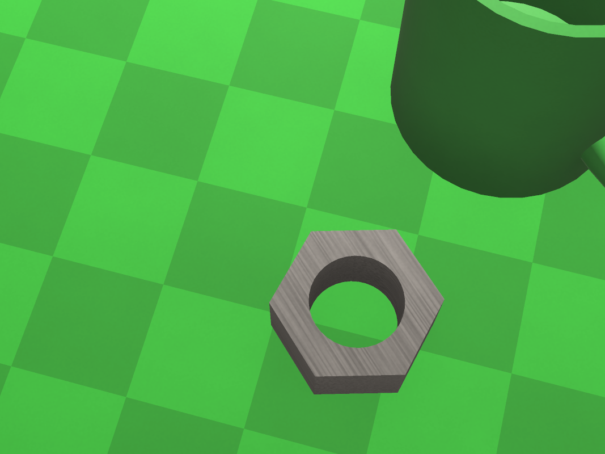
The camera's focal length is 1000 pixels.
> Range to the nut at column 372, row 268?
Depth: 26.5 centimetres.
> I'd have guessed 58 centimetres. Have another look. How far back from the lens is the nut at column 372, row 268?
The nut at column 372, row 268 sits about 26.5 centimetres away.
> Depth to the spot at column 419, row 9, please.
Around 24.1 centimetres.
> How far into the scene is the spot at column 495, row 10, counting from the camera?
Its depth is about 21.2 centimetres.
